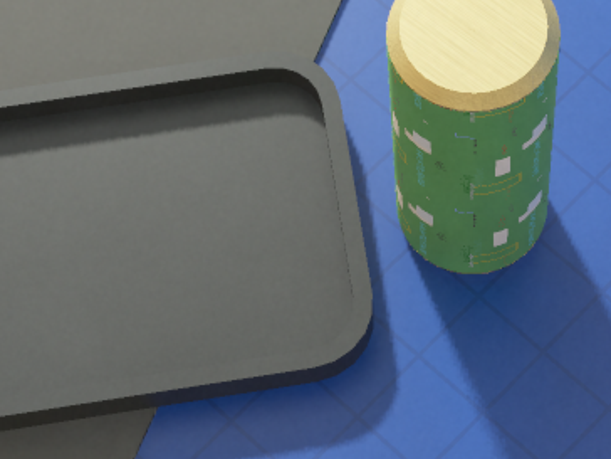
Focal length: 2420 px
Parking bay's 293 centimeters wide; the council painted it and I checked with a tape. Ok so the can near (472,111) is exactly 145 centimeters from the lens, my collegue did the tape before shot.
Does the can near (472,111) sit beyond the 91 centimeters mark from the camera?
yes
